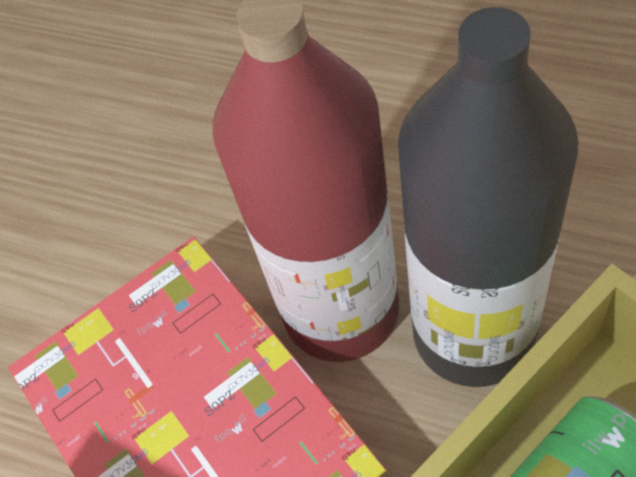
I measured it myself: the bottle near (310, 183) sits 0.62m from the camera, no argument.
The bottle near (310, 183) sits 0.62m from the camera.
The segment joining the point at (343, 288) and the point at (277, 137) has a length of 0.201m.
